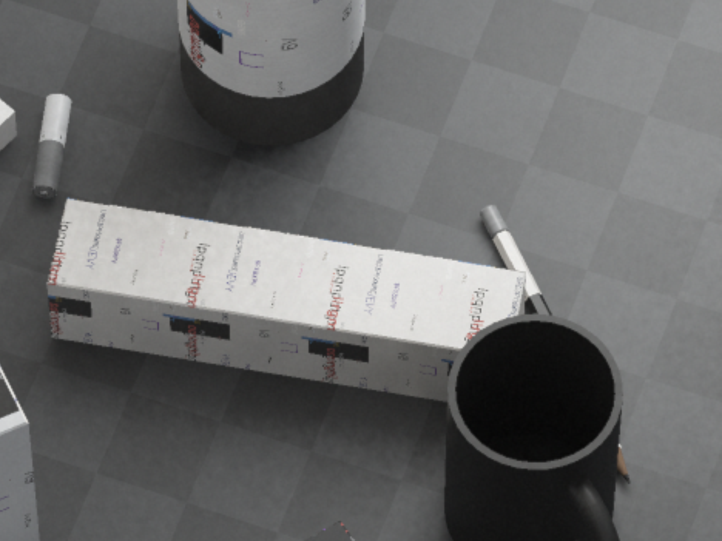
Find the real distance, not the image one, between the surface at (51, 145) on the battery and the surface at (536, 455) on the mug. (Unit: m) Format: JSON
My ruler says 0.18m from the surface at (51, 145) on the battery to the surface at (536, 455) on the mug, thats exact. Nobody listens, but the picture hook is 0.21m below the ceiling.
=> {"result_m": 0.18}
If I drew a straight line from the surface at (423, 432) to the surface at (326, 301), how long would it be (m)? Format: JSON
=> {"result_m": 0.05}
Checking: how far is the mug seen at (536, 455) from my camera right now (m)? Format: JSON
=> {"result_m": 1.97}
